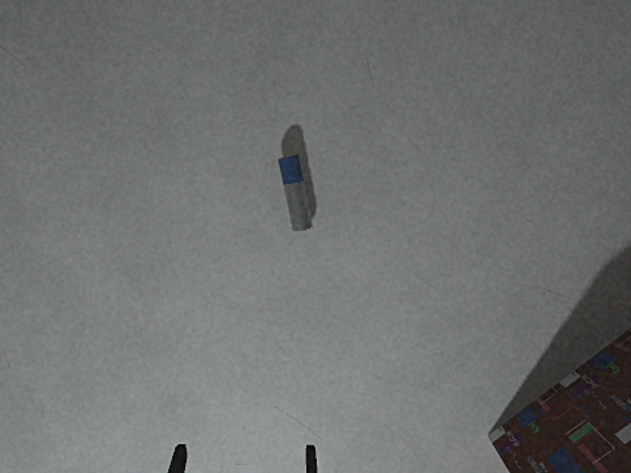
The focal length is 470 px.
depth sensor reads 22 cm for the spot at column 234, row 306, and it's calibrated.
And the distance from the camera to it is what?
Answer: 22 cm
